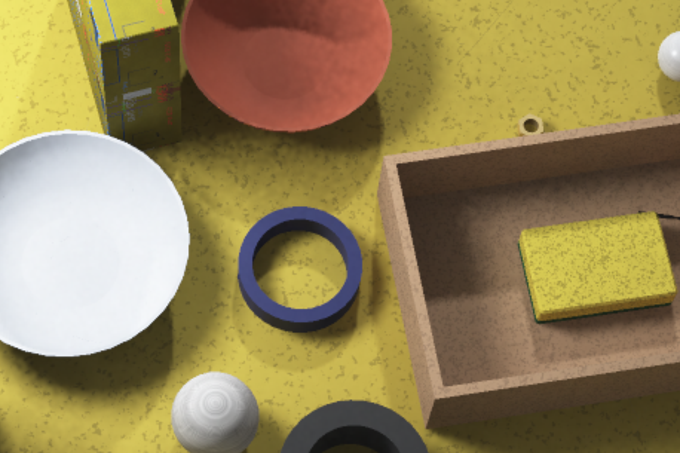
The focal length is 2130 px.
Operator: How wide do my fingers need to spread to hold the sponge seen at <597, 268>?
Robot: I'd put it at 8 centimetres.
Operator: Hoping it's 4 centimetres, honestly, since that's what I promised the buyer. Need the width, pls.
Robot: Around 8 centimetres, I'd say.
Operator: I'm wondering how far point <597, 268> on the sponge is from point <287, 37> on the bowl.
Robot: It's about 32 centimetres.
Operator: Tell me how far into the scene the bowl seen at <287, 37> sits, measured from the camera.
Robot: Depth: 179 centimetres.
